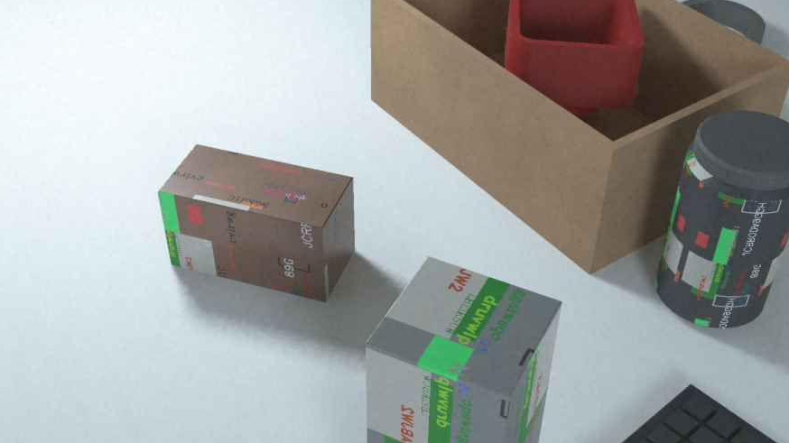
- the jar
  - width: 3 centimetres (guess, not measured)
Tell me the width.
Roughly 7.9 centimetres
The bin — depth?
Roughly 80.6 centimetres
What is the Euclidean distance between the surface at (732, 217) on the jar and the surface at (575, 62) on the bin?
Roughly 19.8 centimetres
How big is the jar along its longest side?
Roughly 15.8 centimetres
